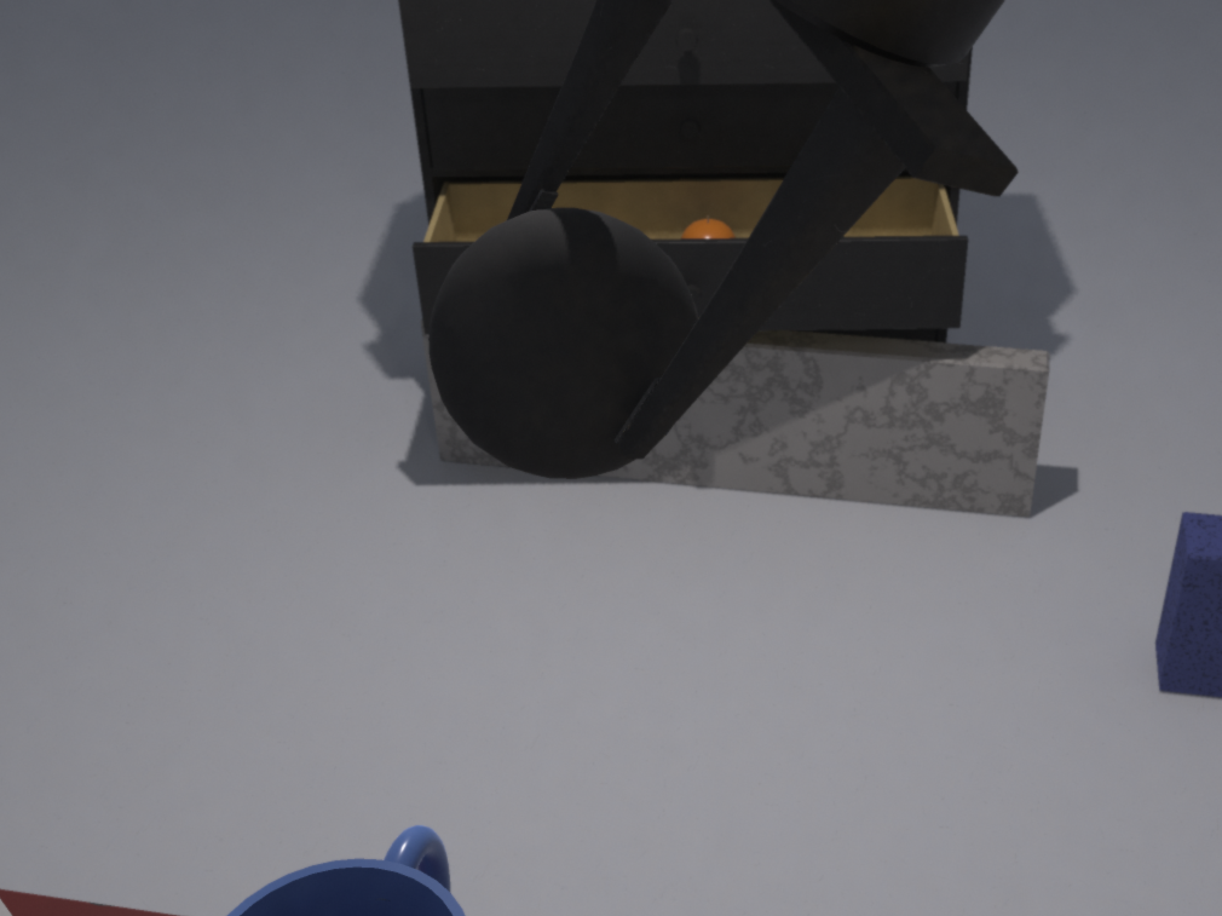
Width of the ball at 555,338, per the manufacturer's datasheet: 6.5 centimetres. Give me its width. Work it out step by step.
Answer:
Real size ≈ 6.5 cm (your figure)
So the width is 6.5 cm.
